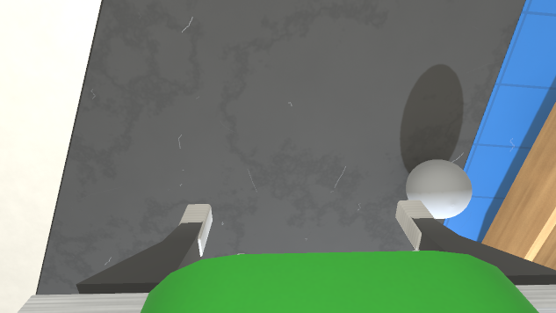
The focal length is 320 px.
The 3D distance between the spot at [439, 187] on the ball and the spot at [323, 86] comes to 3.8 inches.
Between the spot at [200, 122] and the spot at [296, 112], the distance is 2.5 inches.
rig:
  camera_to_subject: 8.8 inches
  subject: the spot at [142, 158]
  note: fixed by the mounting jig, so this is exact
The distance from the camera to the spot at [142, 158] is 8.8 inches.
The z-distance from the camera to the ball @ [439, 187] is 7.7 inches.
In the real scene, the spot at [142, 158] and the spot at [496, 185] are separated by 10.3 inches, point to point.
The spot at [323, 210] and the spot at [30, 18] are 35.2 inches apart.
